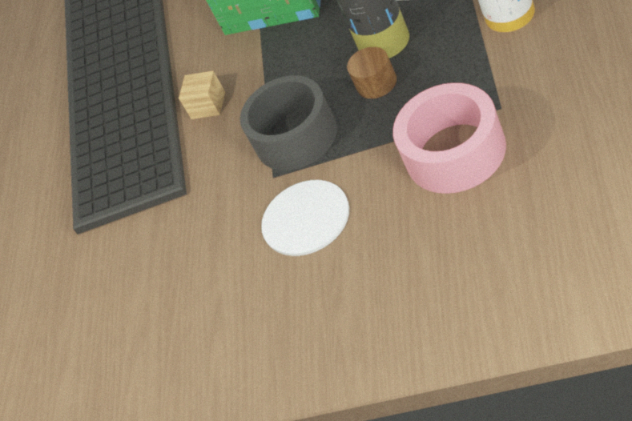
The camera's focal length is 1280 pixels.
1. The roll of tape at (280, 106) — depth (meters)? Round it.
approximately 1.4m
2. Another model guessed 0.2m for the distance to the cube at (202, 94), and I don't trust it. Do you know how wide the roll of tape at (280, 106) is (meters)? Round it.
approximately 0.1m
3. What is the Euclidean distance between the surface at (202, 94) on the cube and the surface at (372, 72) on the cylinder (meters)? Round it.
approximately 0.2m
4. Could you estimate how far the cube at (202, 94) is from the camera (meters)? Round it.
approximately 1.4m
